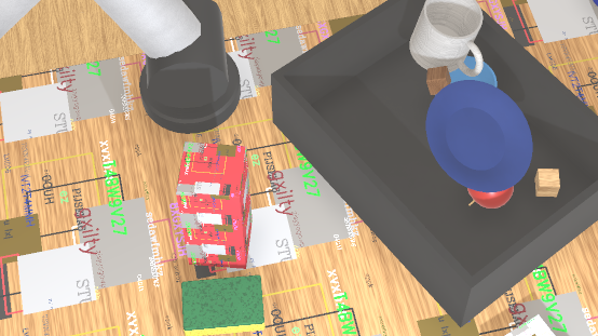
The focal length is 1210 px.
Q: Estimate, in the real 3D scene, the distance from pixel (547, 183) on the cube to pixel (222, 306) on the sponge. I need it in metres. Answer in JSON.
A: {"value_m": 0.47}
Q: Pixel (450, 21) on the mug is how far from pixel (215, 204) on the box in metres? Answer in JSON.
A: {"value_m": 0.46}
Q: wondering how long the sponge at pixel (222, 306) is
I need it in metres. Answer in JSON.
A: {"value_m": 0.1}
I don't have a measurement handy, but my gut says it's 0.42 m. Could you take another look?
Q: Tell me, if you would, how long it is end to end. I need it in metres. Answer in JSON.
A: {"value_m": 0.1}
